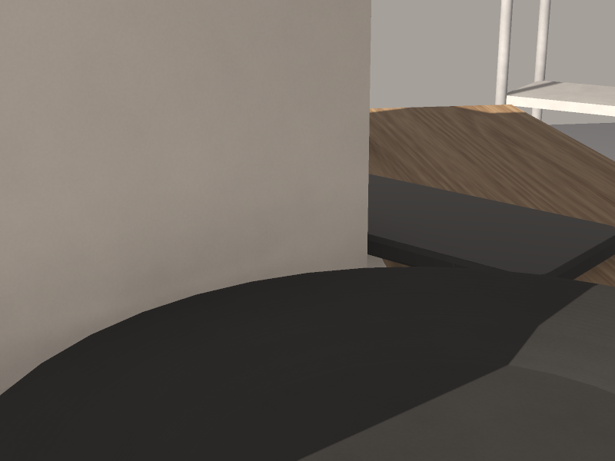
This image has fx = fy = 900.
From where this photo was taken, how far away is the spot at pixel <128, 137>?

Approx. 255 mm

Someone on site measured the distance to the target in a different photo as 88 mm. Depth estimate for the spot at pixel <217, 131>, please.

Approx. 274 mm

